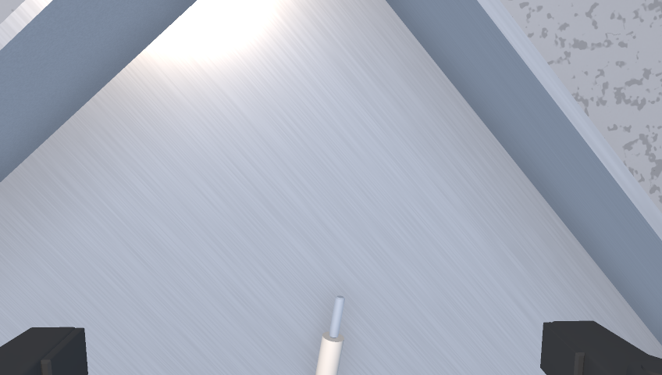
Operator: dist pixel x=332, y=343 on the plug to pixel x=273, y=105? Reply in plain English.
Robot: Just about 10.1 cm.
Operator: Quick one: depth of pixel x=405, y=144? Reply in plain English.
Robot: 20.8 cm or so.
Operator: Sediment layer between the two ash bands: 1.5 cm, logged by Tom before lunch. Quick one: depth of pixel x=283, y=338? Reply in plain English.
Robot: 22.1 cm from the camera.
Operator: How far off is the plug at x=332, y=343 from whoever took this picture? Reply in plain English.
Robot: Roughly 21.2 cm from the viewpoint.
